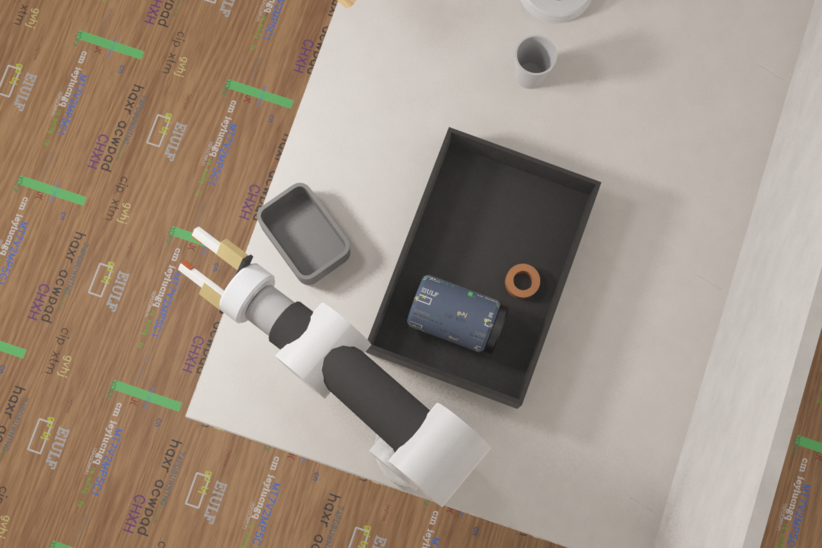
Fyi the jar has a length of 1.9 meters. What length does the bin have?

Approximately 0.15 meters

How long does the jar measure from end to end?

It looks closer to 0.14 meters, so I'd double-check that 1.9 meters.

